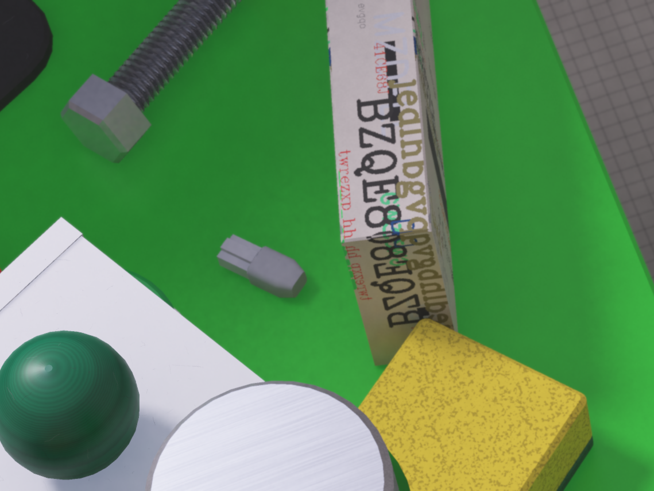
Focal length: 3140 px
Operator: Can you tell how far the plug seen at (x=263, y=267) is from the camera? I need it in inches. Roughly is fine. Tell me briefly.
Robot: About 48 inches from the camera.
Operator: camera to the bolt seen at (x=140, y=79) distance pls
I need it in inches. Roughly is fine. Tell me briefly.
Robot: 50 inches from the camera.
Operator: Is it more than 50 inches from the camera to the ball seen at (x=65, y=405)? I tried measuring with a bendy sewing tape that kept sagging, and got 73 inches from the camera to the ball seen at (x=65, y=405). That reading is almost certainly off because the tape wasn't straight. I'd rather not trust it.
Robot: No.
